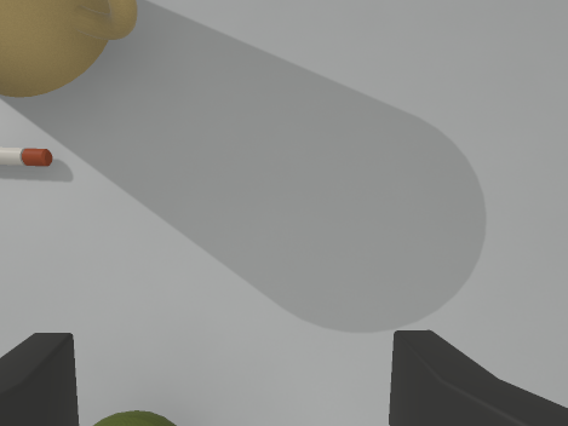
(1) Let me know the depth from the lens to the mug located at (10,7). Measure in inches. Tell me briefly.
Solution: About 6.4 inches.
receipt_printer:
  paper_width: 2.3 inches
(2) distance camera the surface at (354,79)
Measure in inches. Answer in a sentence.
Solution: It's 7.5 inches away.
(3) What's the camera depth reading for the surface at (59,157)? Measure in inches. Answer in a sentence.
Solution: That's 7.4 inches.
